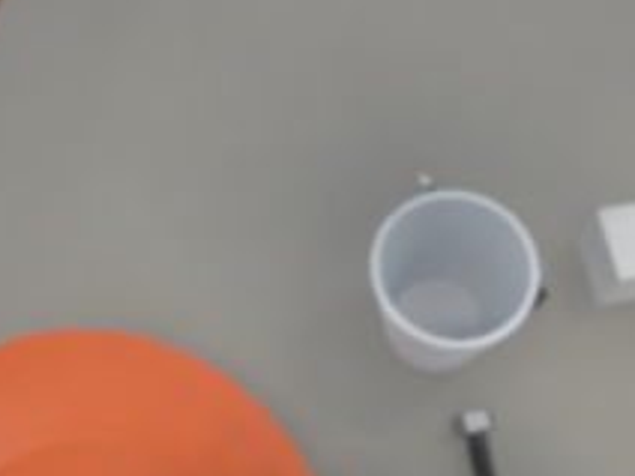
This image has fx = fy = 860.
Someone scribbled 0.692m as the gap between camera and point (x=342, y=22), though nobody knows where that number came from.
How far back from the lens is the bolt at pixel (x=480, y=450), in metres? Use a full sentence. Along the camera's viewing axis, the bolt at pixel (x=480, y=450) is 0.388m out.
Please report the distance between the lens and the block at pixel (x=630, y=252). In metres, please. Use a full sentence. The block at pixel (x=630, y=252) has a depth from the camera of 0.401m.
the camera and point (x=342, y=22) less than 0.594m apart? yes
